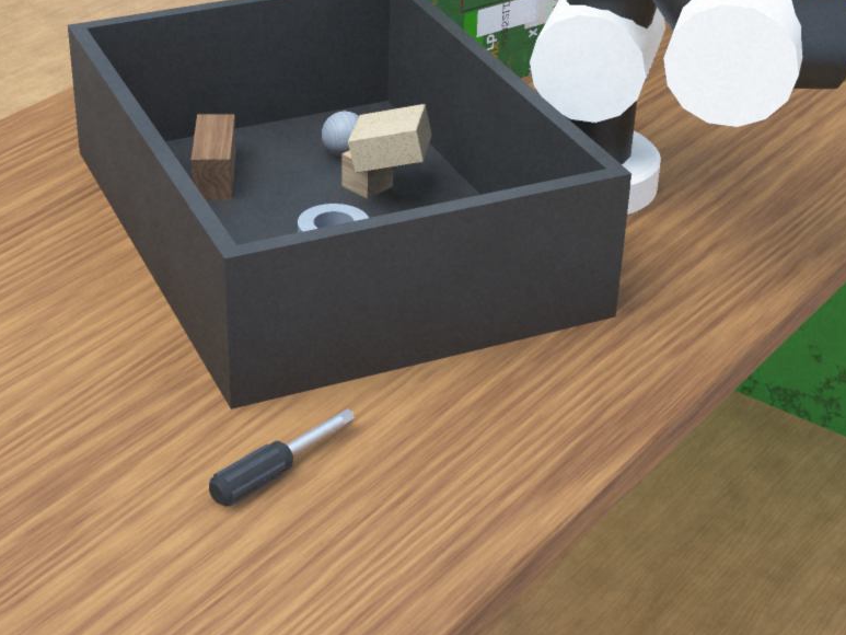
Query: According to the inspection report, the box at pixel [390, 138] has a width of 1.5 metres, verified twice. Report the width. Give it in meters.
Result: That 1.5 metres doesn't fit this picture. I'd estimate 0.07 metres.
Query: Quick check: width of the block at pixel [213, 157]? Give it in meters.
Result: around 0.03 metres
